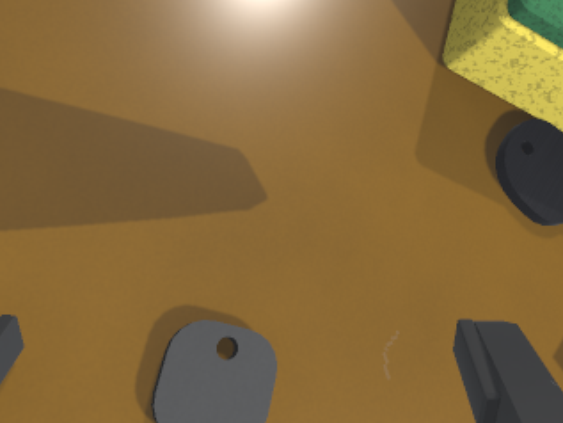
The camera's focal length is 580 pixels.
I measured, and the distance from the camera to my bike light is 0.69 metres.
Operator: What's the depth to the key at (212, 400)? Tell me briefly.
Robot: The camera sees the key at (212, 400) at a depth of 0.103 metres.
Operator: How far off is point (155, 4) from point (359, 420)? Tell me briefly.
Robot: Measured in 3D, the distance from point (359, 420) to point (155, 4) is 0.094 metres.
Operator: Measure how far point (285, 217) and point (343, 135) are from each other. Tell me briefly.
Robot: The vector from point (285, 217) to point (343, 135) has a length of 0.024 metres.
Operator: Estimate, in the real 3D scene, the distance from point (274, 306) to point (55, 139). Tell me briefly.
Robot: The direct distance between point (274, 306) and point (55, 139) works out to 0.051 metres.
